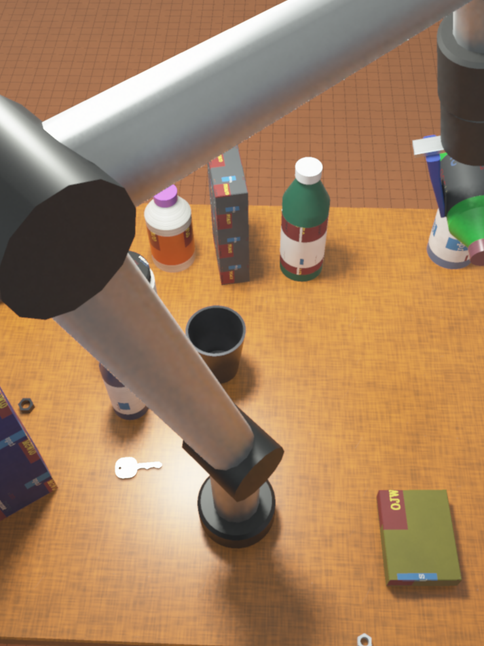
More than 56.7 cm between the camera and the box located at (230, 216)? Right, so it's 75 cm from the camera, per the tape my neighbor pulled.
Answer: yes
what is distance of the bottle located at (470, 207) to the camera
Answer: about 61.3 cm
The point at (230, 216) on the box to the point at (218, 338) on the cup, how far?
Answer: about 13 cm
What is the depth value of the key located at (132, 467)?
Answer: about 71.6 cm
